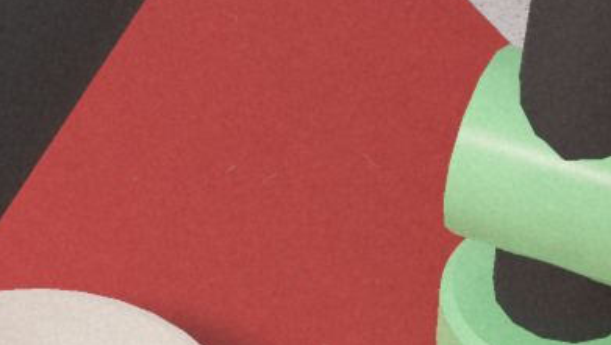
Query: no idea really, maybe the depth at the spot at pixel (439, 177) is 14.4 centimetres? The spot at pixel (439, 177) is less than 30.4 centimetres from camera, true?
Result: No
